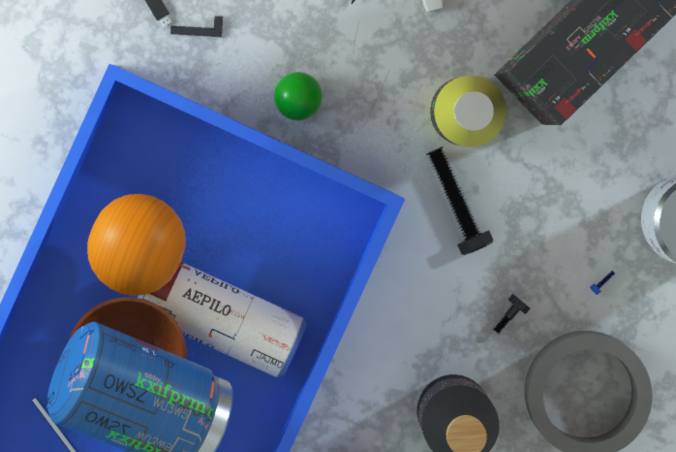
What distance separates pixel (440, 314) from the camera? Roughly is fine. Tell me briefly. Somewhere near 2.8 m.
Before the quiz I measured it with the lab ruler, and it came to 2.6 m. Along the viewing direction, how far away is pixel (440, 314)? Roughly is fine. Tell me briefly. From what you told me, 2.6 m.
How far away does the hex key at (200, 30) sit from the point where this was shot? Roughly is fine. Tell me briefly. 2.6 m from the camera.
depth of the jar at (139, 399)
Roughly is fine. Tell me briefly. 2.5 m from the camera.
